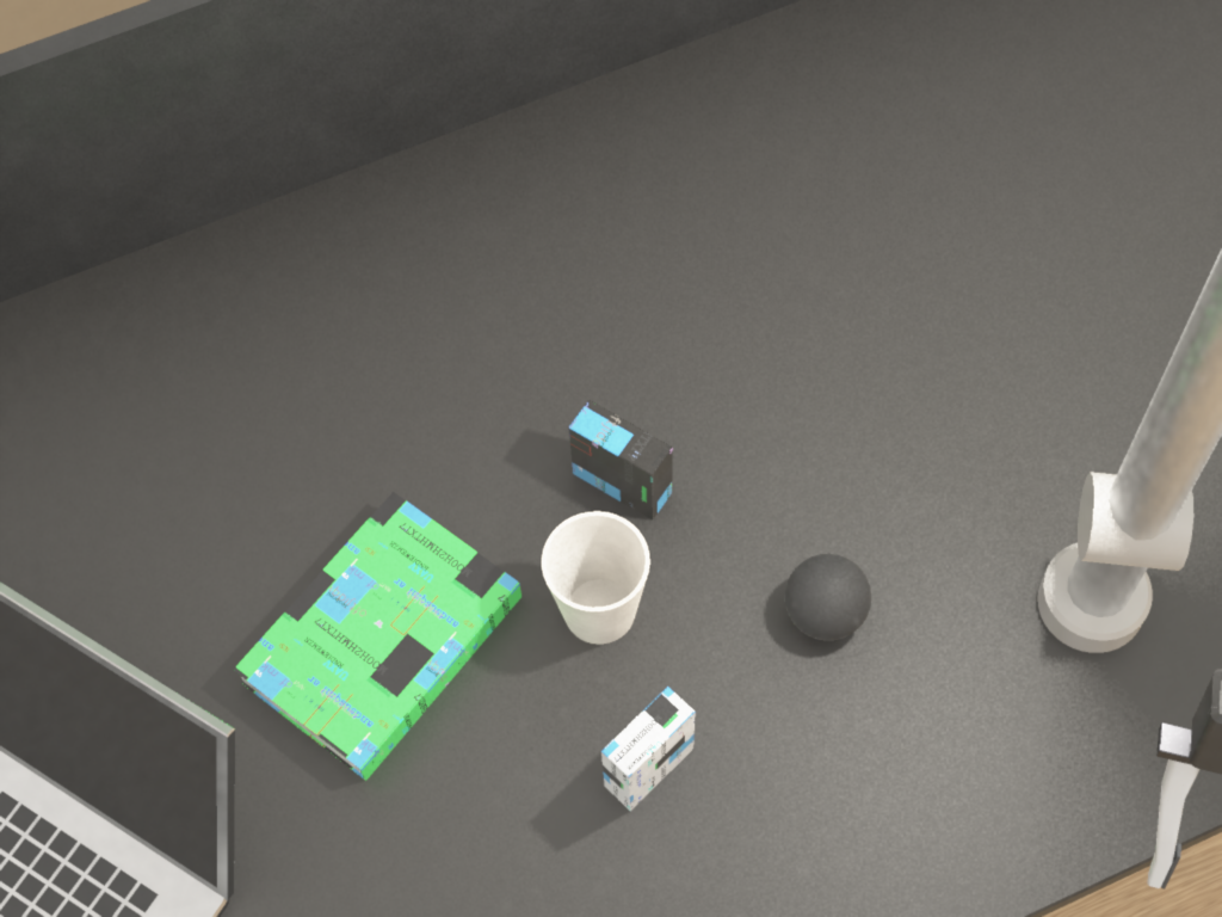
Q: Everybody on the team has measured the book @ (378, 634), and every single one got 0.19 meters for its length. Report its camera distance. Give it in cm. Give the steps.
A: True span ≈ 19.0 cm (your figure)
Edges: (298, 726), (457, 538)
Apparent span = √((457 − 298)² + (726 − 538)²) = 246 px
Focal length ≈ 1960 px
Distance = focal length × true span / apparent span = 1960 × 19.0 / 246 = 151.4 cm
